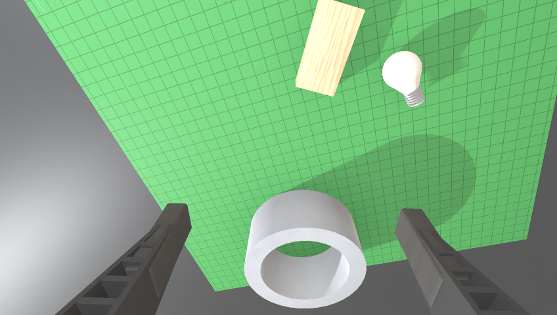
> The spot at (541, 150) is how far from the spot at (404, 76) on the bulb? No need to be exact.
0.15 m
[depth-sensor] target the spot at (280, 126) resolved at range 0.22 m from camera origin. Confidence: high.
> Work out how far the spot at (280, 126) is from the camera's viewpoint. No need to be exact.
0.22 m
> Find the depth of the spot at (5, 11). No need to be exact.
0.18 m
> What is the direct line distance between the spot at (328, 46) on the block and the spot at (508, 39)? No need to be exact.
0.13 m
